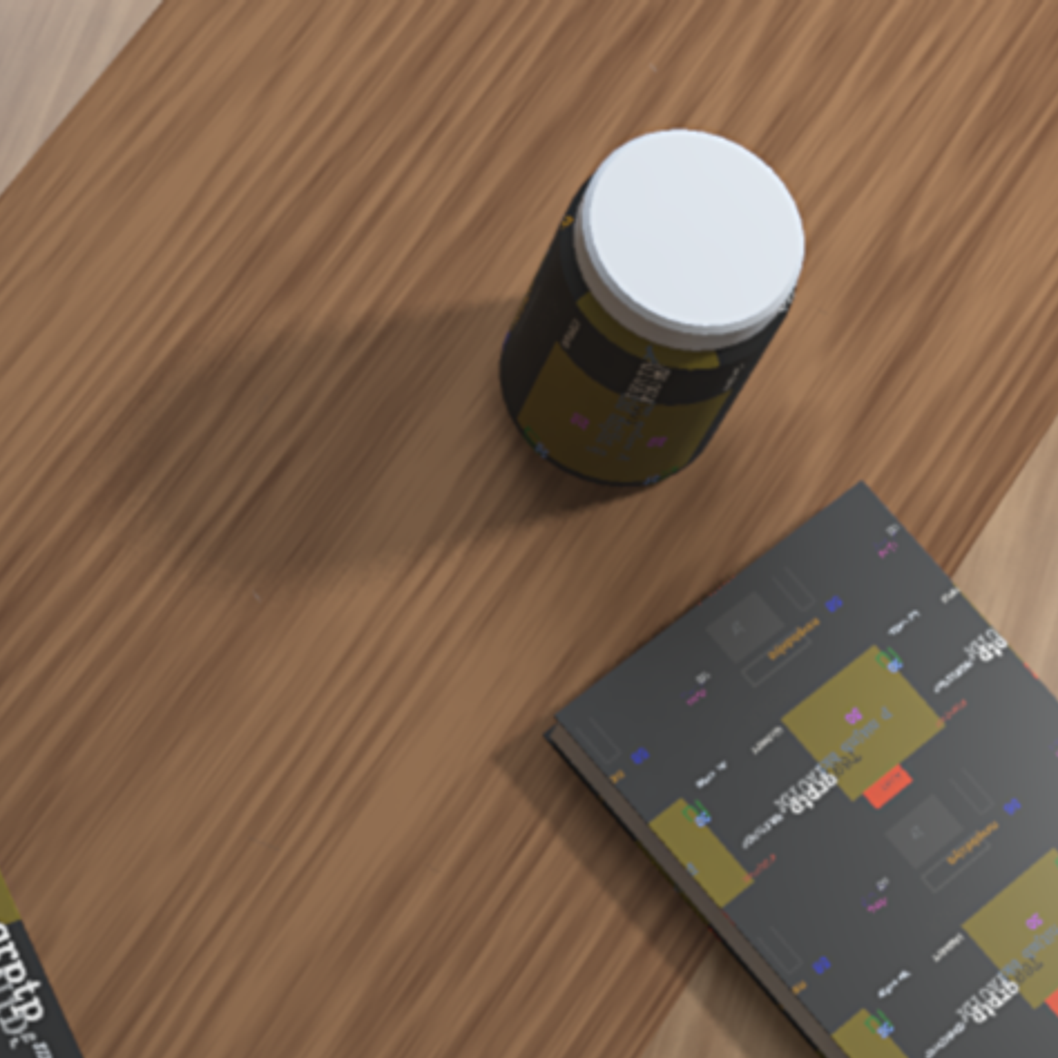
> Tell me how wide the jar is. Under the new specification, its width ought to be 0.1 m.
0.07 m.
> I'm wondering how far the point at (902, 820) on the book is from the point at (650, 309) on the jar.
0.19 m.
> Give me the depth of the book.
1.36 m.
